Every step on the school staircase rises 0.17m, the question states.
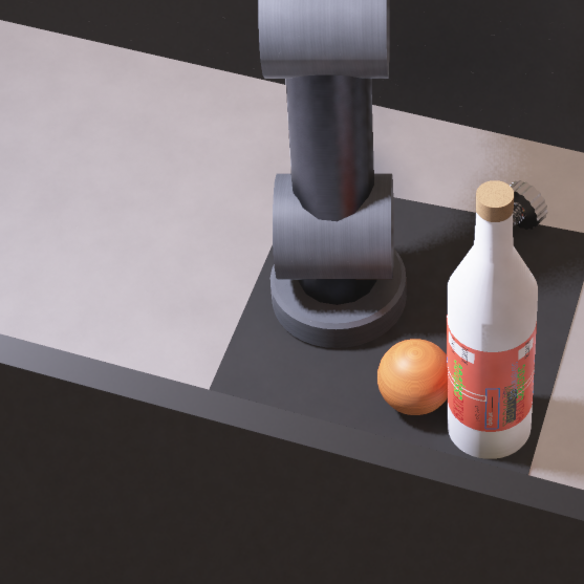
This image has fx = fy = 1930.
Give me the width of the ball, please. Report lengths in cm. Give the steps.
Distance ≈ 172.1 cm
Endpoints: (377, 376), (447, 376)
Size in the image = 447 - 377 = 70 px
True size = distance × size in the image / focal length = 172.1 × 70 / 1930 = 6.2 cm
